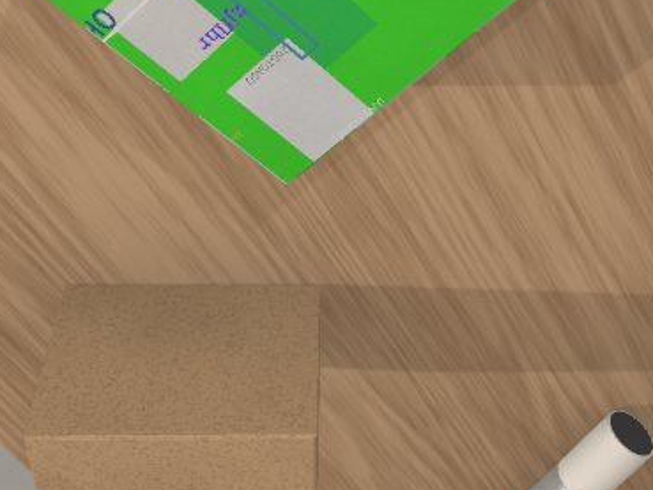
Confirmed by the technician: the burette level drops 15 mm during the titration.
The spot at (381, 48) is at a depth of 231 mm.
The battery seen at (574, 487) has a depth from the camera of 367 mm.
